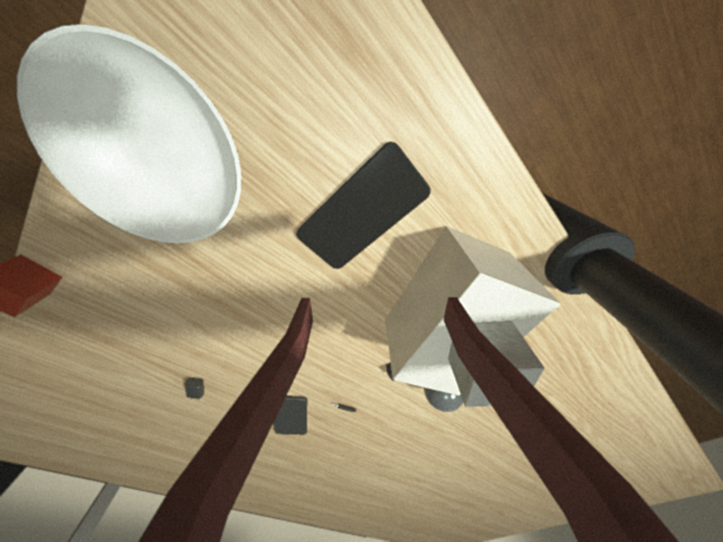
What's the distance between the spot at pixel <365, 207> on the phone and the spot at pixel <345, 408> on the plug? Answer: roughly 40.5 cm
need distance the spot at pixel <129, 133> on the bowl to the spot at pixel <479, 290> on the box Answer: roughly 34.5 cm
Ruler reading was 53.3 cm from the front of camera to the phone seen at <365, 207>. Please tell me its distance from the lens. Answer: 53.3 cm
